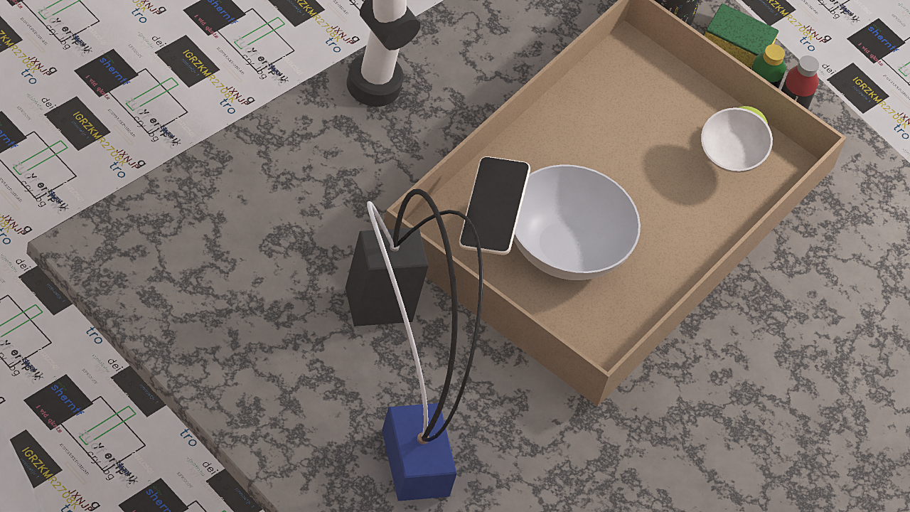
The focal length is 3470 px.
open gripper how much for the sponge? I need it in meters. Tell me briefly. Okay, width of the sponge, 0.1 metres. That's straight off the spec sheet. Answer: 0.1 metres
